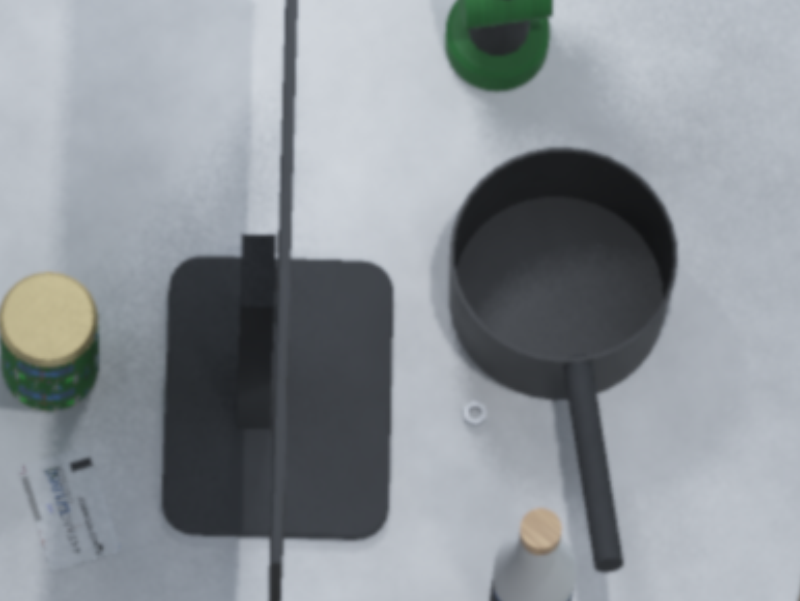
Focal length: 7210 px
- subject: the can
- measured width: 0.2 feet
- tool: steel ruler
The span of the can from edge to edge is 0.2 feet.
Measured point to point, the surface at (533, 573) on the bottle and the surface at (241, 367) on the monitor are 0.7 feet apart.
